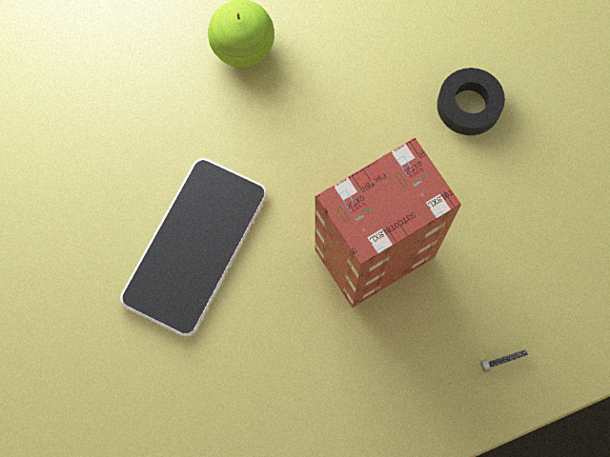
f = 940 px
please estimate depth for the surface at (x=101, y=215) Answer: 88 centimetres
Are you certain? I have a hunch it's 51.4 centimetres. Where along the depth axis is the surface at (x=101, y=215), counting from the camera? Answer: 88 centimetres
